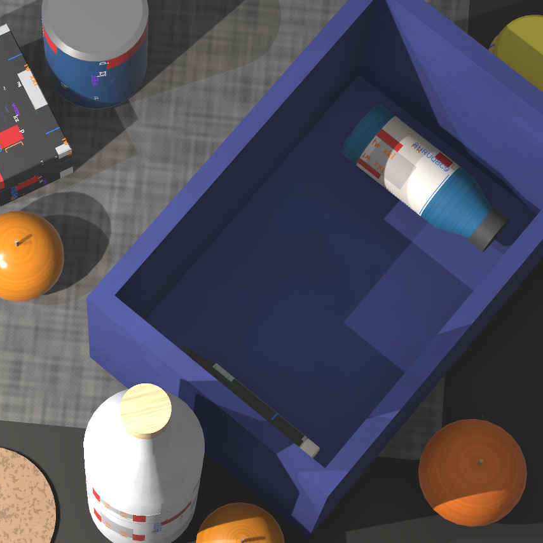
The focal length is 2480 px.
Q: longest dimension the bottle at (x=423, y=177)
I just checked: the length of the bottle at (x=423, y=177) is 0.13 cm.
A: 0.13 cm can't be right. It looks like about 0.13 metres.
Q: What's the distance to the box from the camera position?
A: 1.74 metres.
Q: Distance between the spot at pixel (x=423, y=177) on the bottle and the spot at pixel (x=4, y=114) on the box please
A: 0.3 metres.
